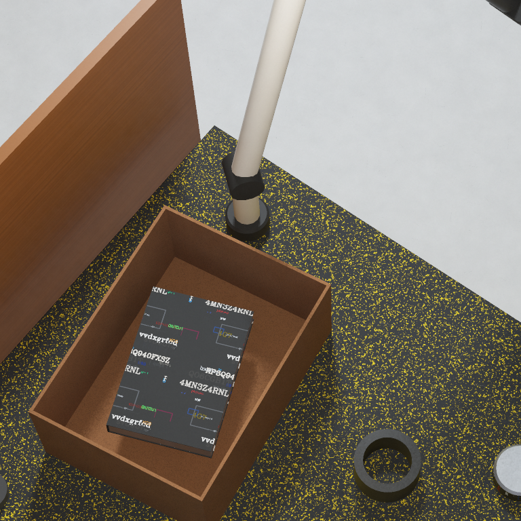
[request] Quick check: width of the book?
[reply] 0.17 metres
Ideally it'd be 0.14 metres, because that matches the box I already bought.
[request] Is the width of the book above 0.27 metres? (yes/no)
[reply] no
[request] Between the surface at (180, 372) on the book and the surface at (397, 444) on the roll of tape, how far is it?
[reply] 0.36 metres
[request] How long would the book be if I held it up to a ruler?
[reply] 0.25 metres
